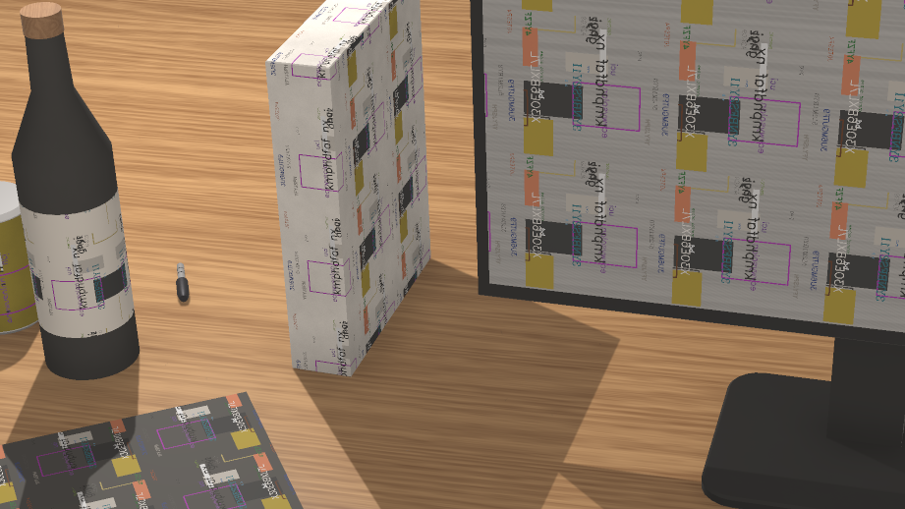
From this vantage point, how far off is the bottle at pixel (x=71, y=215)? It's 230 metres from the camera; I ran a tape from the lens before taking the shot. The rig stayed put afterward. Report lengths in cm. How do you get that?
230 metres can't be right, so I'll go by the picture.
True size ≈ 7.4 cm
Endpoints: (19, 198), (116, 182)
Size in the image = sqrt((116 - 19)^2 + (198 - 182)^2) = 98 px
Focal length ≈ 1920 px
Depth = focal length * true size / size in the image = 1920 * 7.4 / 98 = 145.0 cm
